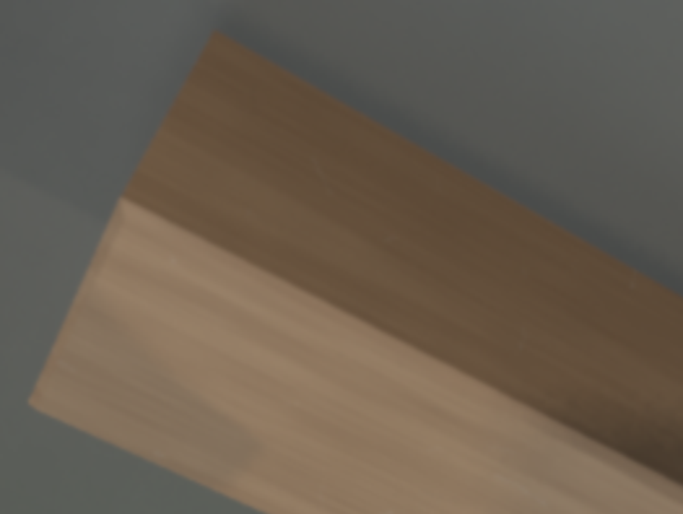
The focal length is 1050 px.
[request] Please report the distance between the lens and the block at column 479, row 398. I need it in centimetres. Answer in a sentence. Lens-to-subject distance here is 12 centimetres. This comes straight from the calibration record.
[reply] The camera is 12 centimetres from the block at column 479, row 398.
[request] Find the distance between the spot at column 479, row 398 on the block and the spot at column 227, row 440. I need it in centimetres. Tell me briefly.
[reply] 3.5 centimetres
